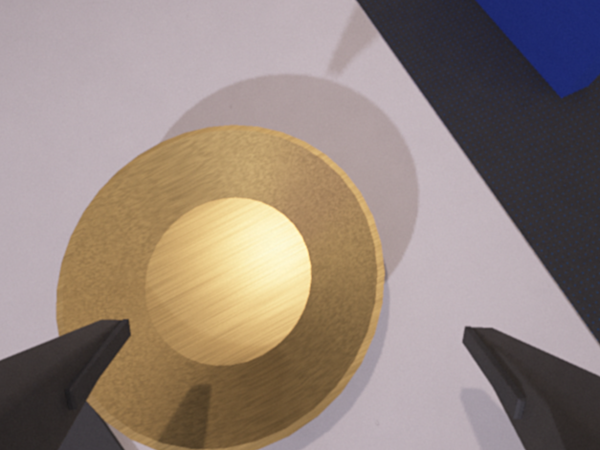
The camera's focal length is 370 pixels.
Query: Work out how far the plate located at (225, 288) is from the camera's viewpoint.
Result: ~18.5 cm
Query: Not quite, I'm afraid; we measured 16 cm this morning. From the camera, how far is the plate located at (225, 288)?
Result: 16 cm
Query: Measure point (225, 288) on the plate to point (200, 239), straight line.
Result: ~2.6 cm
